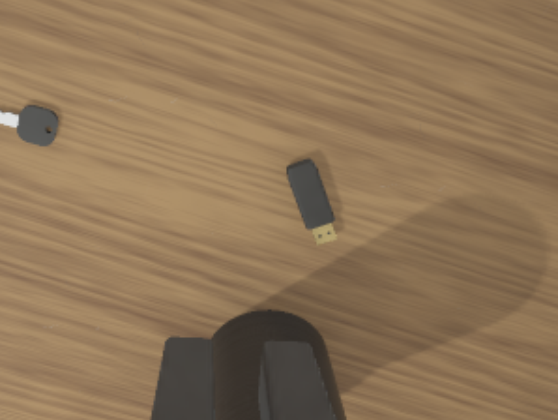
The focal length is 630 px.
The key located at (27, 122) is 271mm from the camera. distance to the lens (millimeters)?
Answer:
271mm
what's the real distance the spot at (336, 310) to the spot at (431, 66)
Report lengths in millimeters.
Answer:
130mm
